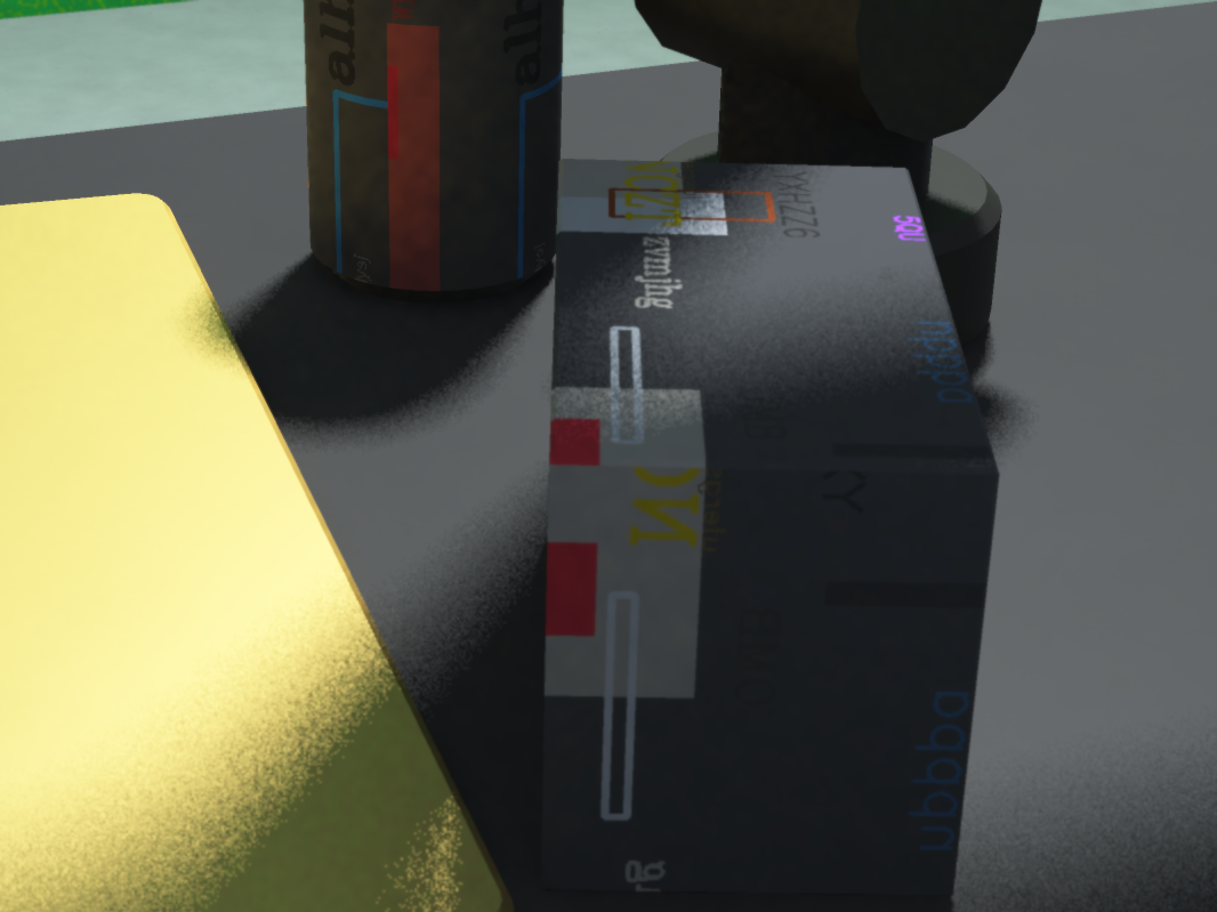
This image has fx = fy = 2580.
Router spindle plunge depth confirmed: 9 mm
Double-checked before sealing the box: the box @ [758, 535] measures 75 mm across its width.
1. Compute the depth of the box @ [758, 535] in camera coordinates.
435 mm
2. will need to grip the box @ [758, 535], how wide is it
75 mm
